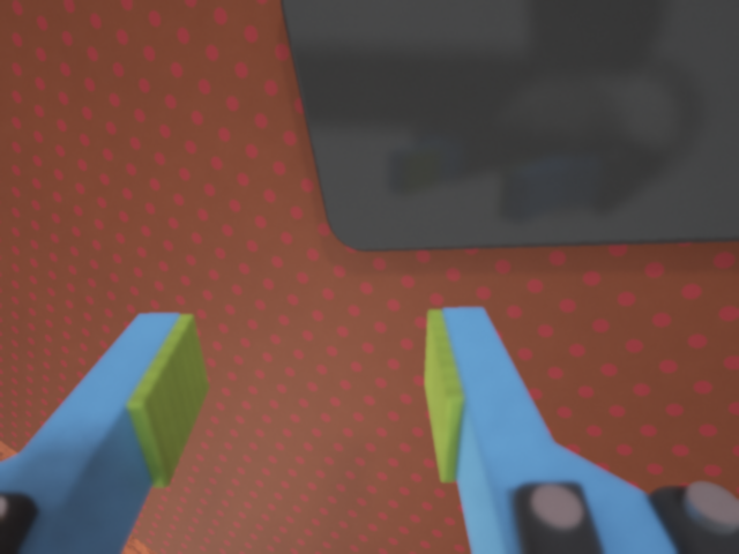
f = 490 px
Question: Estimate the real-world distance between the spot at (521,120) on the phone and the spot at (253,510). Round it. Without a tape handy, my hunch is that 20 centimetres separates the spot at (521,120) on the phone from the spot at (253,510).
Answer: It comes to 21 centimetres.

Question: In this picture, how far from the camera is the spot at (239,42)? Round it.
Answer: Estimated at 14 centimetres.

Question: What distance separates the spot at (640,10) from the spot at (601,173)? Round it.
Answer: ~3 centimetres

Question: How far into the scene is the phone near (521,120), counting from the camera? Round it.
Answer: About 11 centimetres from the camera.

